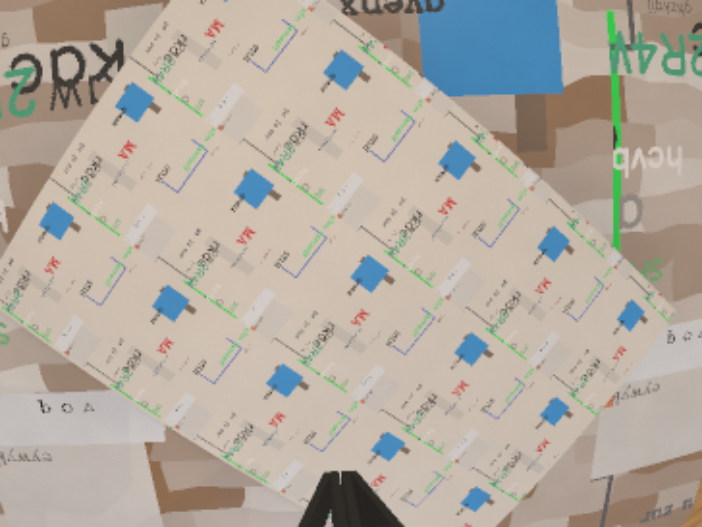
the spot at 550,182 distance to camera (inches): 9.7
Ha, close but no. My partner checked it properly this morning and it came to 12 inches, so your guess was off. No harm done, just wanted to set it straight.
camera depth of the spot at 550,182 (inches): 12
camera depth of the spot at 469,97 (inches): 11.4
